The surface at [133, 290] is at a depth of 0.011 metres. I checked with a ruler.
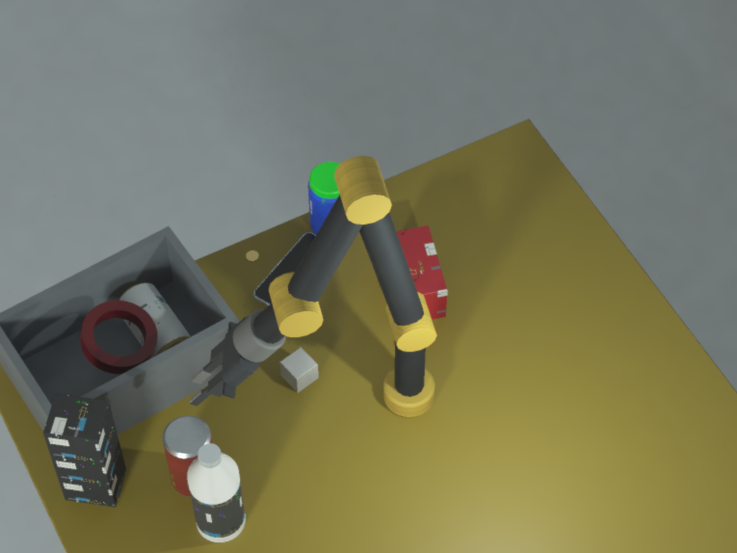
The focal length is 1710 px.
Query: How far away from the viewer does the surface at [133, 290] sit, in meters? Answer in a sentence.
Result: That 0.011 metres doesn't fit this picture. I'd estimate 2.52 metres.
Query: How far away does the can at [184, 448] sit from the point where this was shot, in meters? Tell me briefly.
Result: 2.31 metres, roughly.
